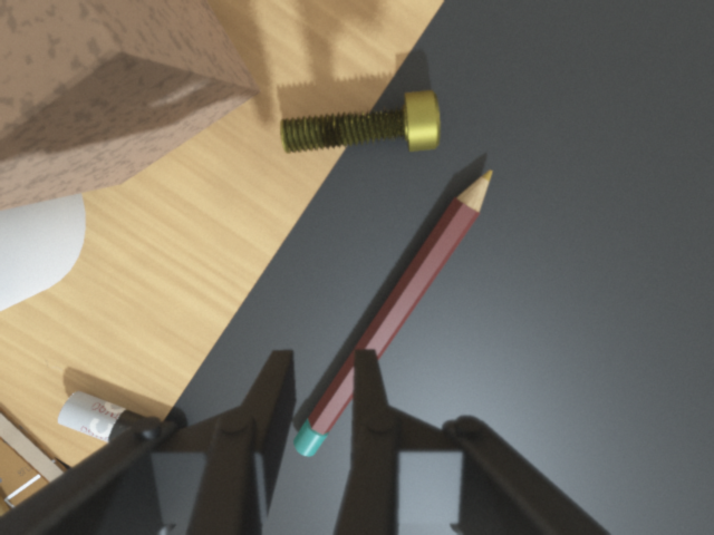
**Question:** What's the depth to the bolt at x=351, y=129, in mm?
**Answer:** 150

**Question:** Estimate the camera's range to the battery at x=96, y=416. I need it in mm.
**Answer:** 190

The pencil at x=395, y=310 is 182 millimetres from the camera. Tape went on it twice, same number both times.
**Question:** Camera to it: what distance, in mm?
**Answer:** 182

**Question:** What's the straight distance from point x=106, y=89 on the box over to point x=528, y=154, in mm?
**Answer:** 140

